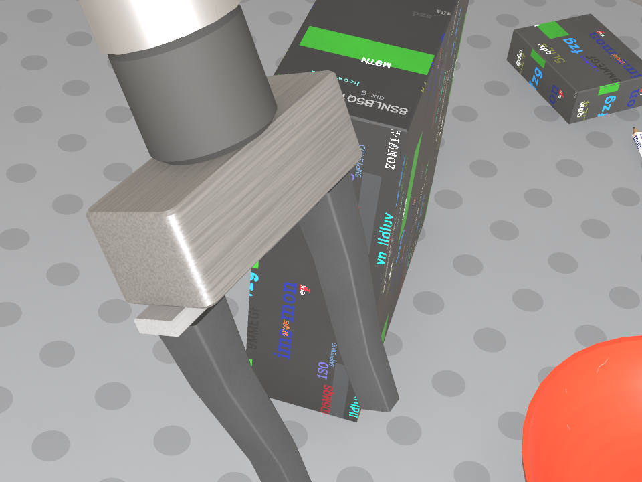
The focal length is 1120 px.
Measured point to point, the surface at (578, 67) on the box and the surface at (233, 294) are 311 millimetres apart.
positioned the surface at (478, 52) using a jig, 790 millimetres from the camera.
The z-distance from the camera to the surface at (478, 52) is 790 millimetres.
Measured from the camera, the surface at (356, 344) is 407 millimetres away.
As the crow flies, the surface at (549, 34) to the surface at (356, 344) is 425 millimetres.
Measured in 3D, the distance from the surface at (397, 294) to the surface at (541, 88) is 233 millimetres.
